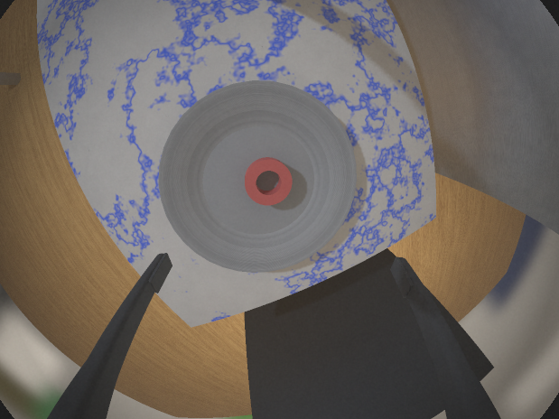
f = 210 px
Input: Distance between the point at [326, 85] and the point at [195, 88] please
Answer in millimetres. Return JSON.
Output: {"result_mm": 173}
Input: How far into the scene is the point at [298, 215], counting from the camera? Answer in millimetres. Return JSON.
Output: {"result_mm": 308}
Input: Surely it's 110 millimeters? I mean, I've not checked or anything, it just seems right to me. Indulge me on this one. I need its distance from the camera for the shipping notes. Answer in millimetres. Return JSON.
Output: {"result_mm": 308}
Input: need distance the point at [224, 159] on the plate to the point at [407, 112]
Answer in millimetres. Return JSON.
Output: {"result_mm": 298}
